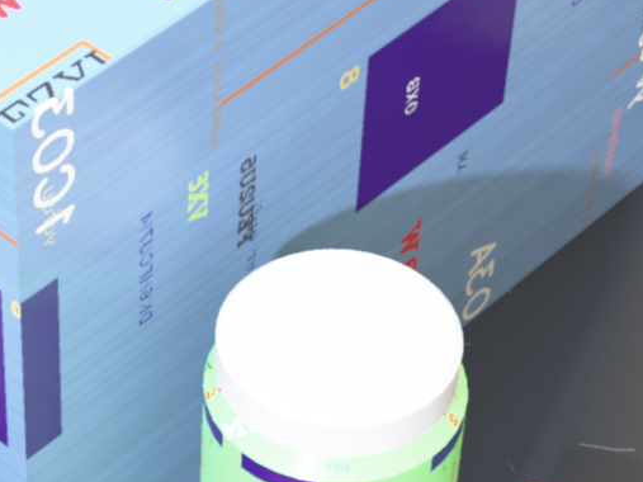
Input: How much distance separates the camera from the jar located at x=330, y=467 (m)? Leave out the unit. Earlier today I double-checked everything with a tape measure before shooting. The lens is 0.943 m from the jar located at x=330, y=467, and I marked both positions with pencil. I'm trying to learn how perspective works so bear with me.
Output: 0.943
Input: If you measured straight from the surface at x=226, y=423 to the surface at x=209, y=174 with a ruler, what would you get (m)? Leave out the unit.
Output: 0.087
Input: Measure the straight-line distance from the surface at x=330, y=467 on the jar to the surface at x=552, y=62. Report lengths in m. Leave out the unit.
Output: 0.261
